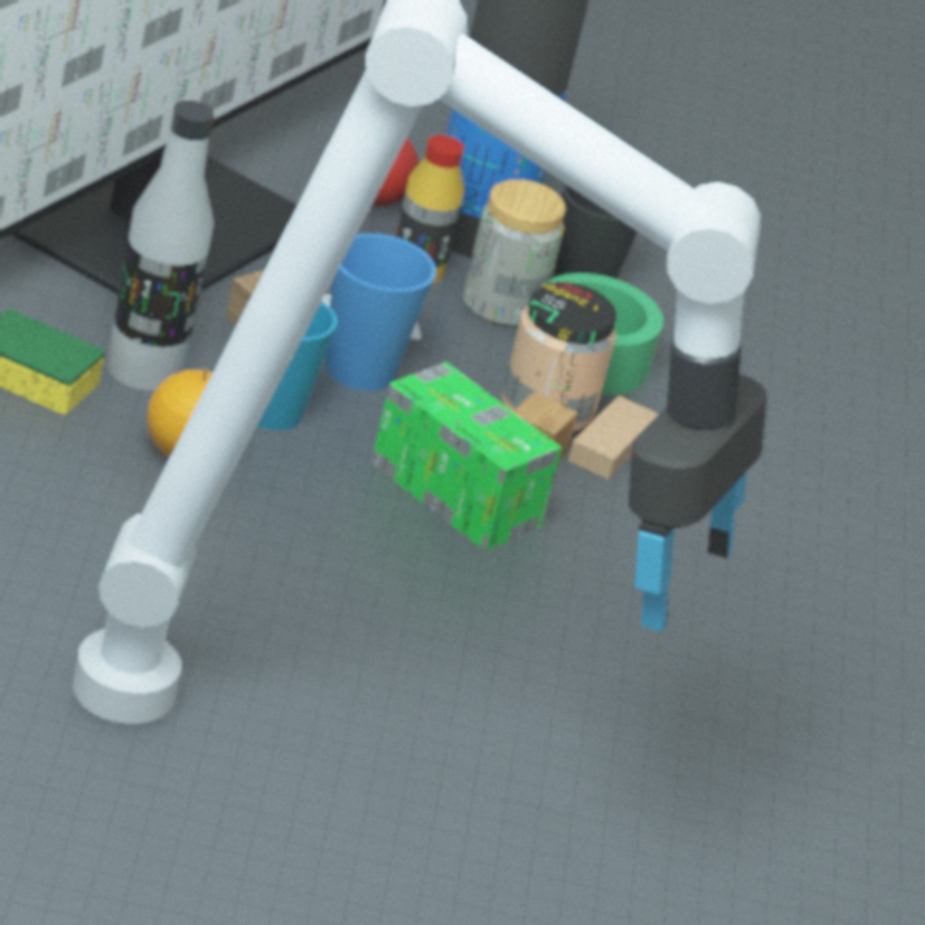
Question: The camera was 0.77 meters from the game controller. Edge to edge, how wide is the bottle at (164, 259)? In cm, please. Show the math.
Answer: Depth ≈ 280.8 cm
Edge pixels: (130, 237), (206, 252)
Size in pixels = √((206 - 130)² + (252 - 237)²) = 77 px
Focal length ≈ 3760 px
Actual size = depth · size in pixels / focal length = 280.8 · 77 / 3760 = 5.8 cm
